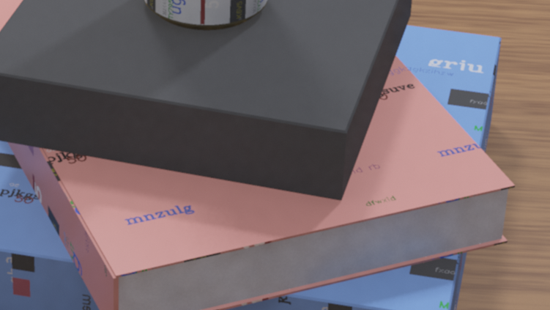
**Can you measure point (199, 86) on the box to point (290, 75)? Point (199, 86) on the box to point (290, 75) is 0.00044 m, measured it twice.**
About 0.038 m, going by the photo. Is 0.00044 m a typo?

